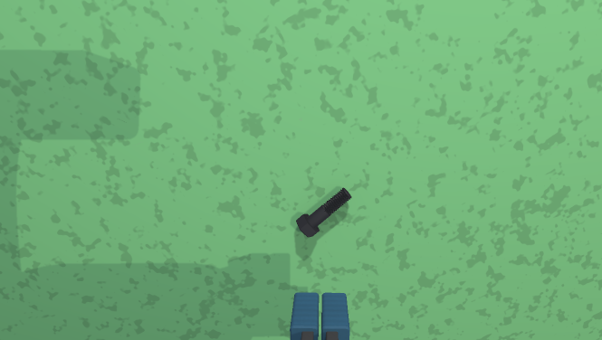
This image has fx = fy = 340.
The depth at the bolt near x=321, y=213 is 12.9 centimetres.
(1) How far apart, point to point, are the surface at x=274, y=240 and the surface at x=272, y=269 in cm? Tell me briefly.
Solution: Measured point to point, the surface at x=274, y=240 and the surface at x=272, y=269 are 1.4 centimetres apart.
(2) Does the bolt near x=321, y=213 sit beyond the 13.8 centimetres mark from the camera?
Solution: no
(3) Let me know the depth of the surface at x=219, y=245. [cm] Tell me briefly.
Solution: In camera coordinates, the surface at x=219, y=245 has a depth of 14.1 centimetres.
